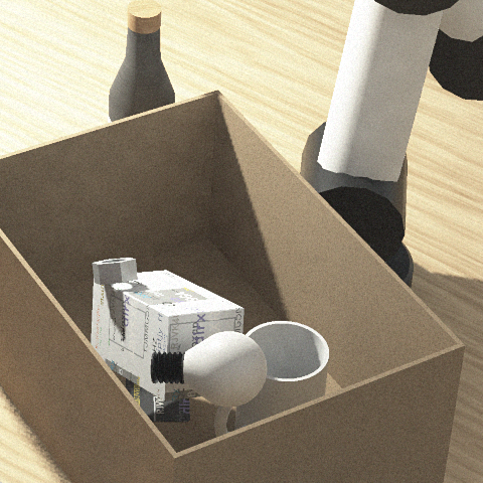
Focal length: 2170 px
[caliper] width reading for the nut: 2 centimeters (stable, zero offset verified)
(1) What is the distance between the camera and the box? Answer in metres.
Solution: The depth is 1.75 meters.
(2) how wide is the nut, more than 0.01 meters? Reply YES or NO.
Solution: YES.
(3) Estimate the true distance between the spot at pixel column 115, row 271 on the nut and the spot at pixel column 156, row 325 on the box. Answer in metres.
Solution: It comes to 0.07 meters.
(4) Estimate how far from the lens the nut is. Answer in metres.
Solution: The depth is 1.79 meters.
